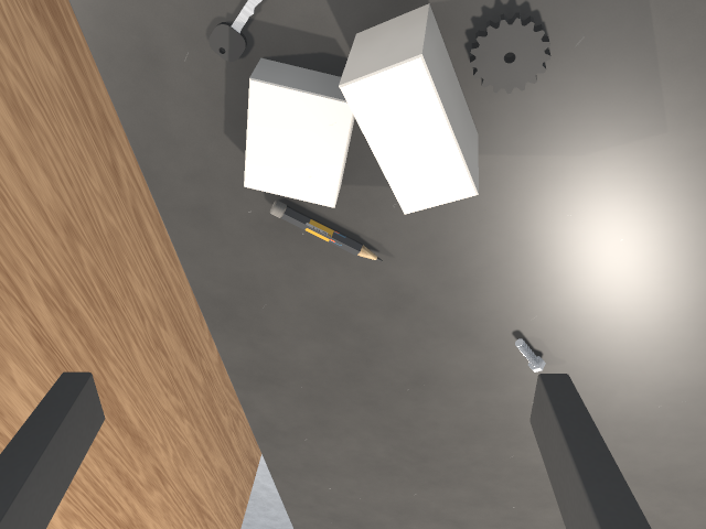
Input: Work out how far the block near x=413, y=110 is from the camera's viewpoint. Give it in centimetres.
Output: ~29.2 centimetres
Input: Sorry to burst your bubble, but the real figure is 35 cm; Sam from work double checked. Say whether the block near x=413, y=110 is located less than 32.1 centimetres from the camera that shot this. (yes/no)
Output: No
